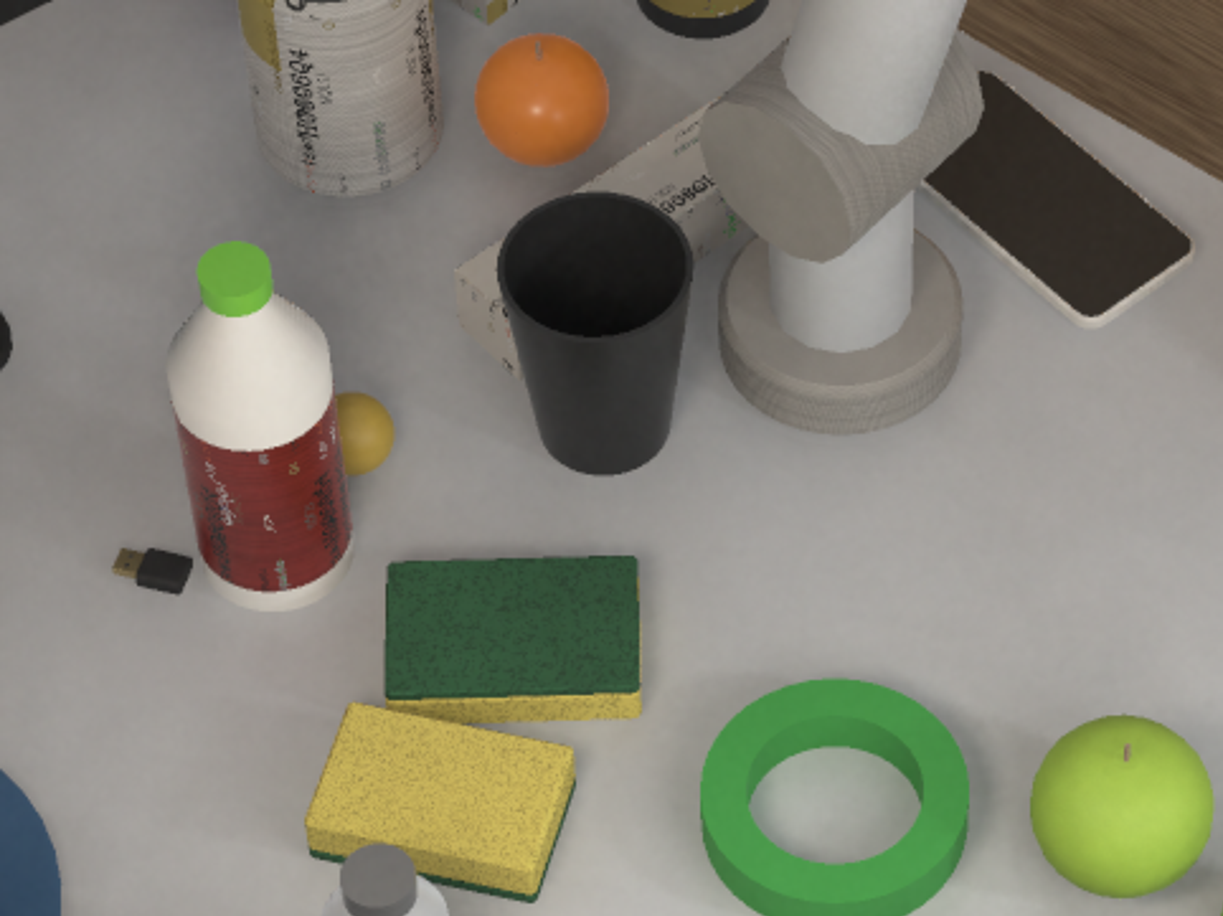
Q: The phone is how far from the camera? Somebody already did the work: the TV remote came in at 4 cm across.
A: ~223 cm
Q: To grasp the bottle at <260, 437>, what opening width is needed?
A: ~7 cm
